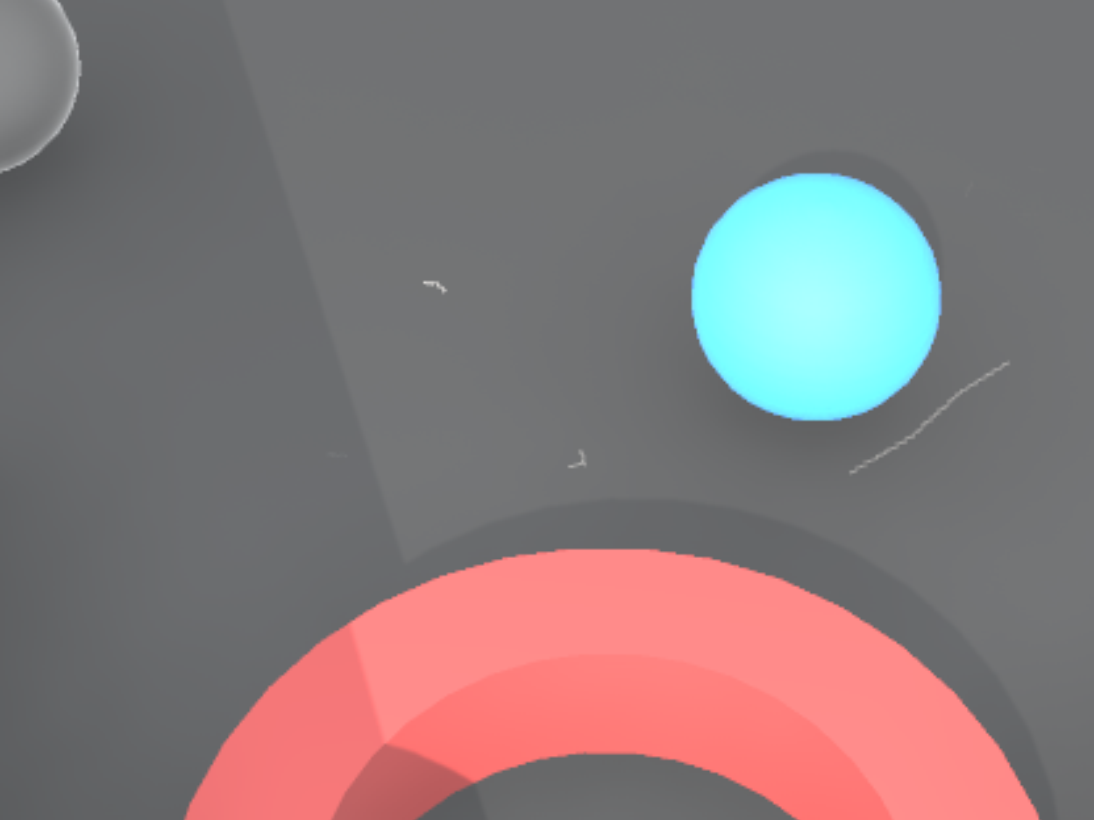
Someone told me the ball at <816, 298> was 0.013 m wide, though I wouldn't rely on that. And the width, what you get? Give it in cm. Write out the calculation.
Distance from the camera ≈ 34.2 cm
Opposite edges: (692, 296), (940, 296)
Apparent size = 940 − 692 = 248 px
Focal length ≈ 2180 px
Actual size = distance from the camera × apparent size / focal length = 34.2 × 248 / 2180 = 3.9 cm
